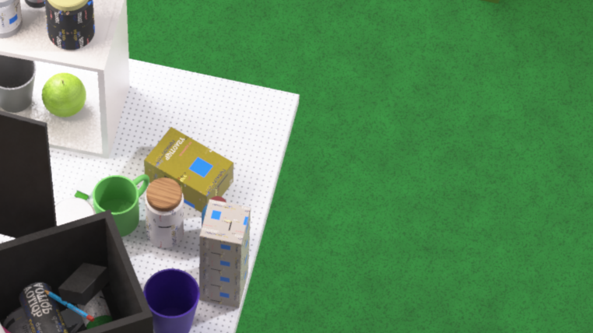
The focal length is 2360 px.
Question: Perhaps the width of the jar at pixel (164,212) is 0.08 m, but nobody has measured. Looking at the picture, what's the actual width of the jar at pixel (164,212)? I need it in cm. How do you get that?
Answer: Distance from the camera ≈ 380.6 cm
Edges: (145, 212), (183, 212)
Apparent size = 183 − 145 = 38 px
Physical size = distance from the camera × apparent size ÷ focal length = 380.6 × 38 ÷ 2360 = 6.1 cm
